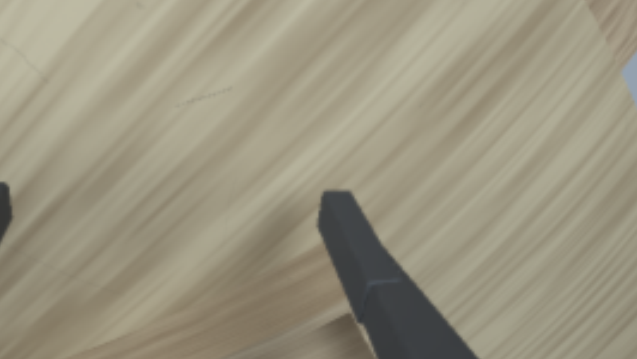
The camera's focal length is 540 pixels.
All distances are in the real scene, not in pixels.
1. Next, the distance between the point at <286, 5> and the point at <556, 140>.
0.108 meters.
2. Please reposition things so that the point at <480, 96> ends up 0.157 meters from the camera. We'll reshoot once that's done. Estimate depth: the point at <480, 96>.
0.161 meters.
